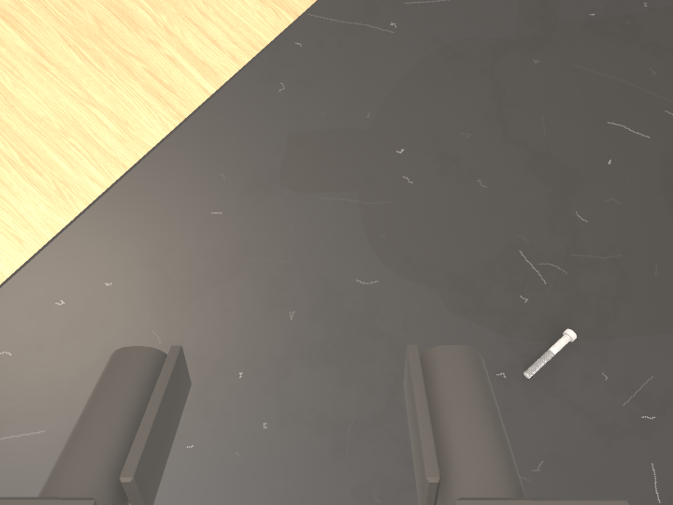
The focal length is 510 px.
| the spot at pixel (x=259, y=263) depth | 20 cm |
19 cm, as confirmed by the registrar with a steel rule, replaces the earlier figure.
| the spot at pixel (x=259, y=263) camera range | 19 cm |
